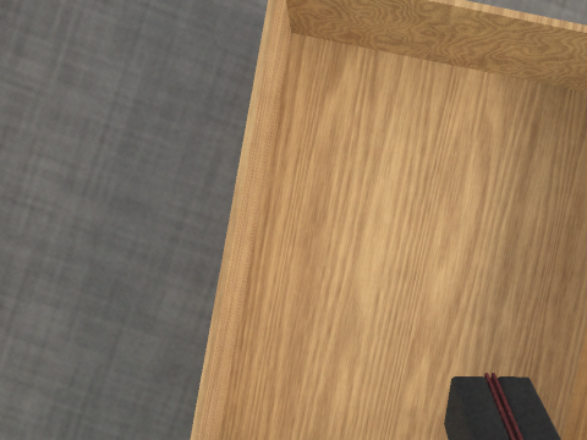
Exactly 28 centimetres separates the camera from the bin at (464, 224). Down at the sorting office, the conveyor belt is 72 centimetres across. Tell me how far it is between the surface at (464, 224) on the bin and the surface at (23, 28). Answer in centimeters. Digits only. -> 29
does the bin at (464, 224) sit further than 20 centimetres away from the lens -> Yes.
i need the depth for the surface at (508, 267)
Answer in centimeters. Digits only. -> 28
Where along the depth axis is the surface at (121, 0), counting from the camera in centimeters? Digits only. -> 28.7
